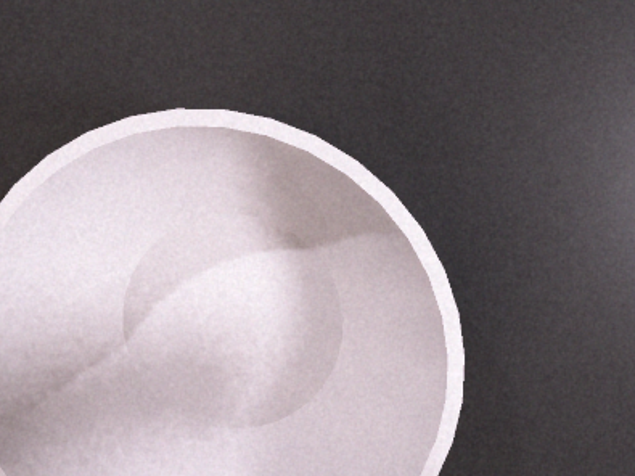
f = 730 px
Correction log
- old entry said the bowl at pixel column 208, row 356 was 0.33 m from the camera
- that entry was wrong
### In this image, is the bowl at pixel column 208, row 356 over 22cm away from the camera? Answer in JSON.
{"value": false}

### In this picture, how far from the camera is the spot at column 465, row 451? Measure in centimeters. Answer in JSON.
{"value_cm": 17.1}

